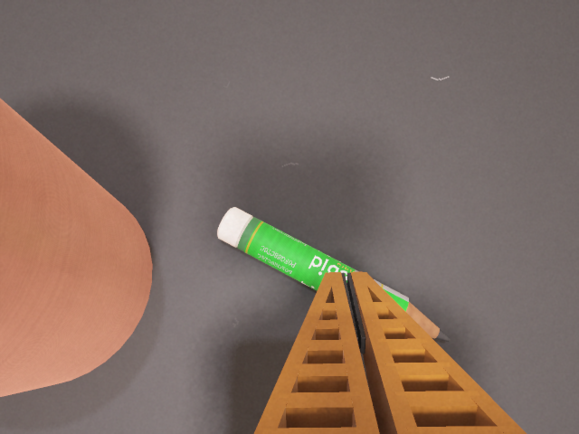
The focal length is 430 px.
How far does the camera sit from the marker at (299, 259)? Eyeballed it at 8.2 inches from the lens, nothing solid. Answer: Approximately 6.5 inches.
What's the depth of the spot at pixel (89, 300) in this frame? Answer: Approximately 4.7 inches.
